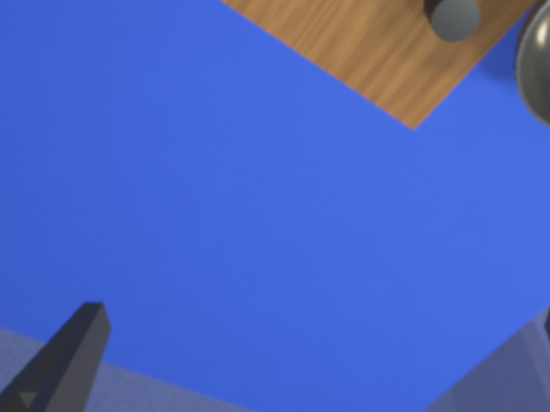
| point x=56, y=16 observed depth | 43.6 cm. |
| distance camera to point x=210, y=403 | 212.8 cm. |
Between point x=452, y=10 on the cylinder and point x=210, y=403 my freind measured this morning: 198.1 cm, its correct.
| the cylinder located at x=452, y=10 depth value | 37.6 cm. |
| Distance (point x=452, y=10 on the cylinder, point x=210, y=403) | 198.1 cm. |
